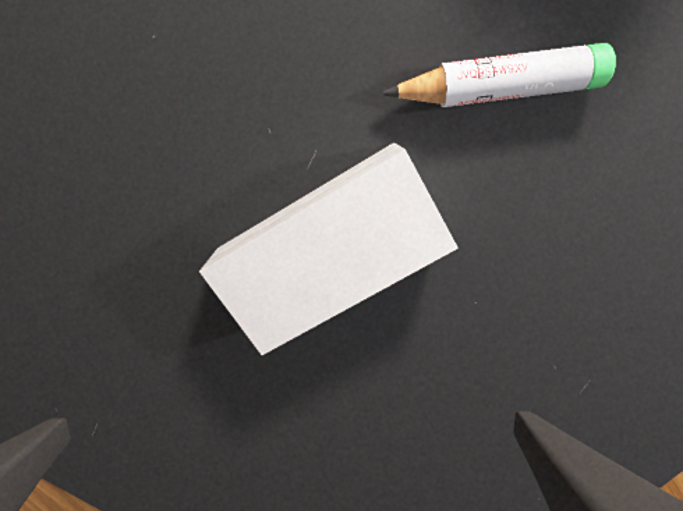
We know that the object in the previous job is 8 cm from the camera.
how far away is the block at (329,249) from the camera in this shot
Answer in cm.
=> 20
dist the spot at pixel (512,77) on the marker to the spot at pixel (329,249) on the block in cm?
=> 11
